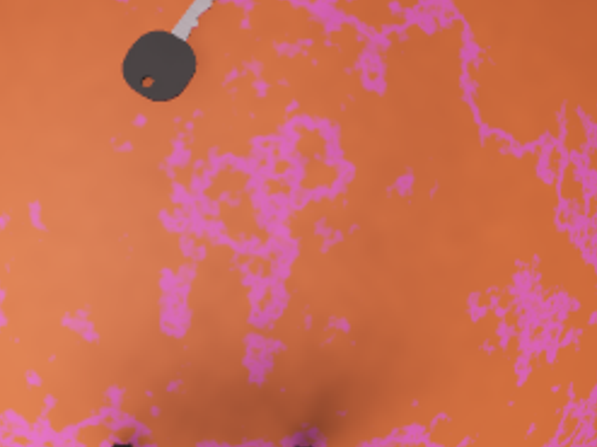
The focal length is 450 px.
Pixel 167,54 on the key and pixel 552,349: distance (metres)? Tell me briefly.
Close to 0.201 m.
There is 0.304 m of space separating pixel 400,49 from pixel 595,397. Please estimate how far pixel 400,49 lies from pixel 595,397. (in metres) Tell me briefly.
0.304 m
